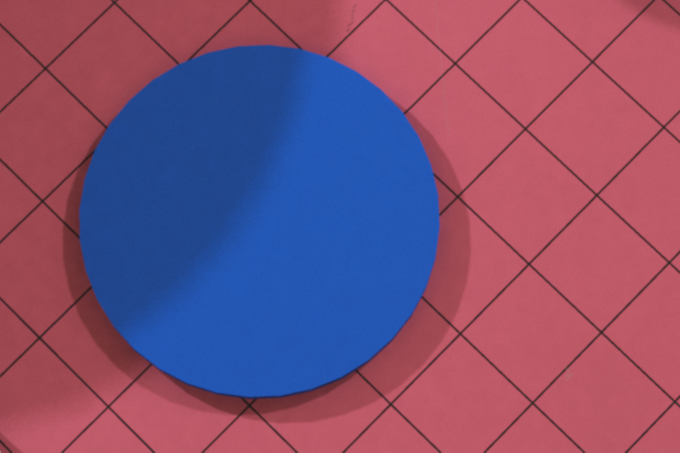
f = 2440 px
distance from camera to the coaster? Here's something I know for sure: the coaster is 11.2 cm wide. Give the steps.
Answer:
Real size ≈ 11.2 cm, as given
Opposite edges: (81, 199), (437, 244)
Size in the image = sqrt((437 - 81)^2 + (244 - 199)^2) = 359 px
Depth = focal length * real size / size in the image = 2440 * 11.2 / 359 = 76.1 cm
